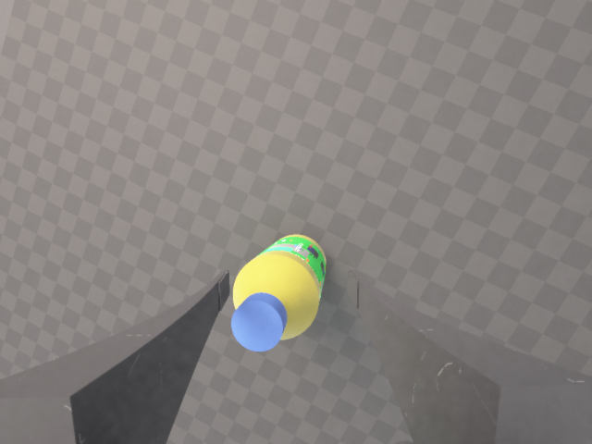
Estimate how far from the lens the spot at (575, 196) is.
25.4cm
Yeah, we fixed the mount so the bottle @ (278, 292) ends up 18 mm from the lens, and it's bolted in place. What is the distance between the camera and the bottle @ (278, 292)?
I think there's been a mix-up: it looks like 17.6cm, not 18 mm.
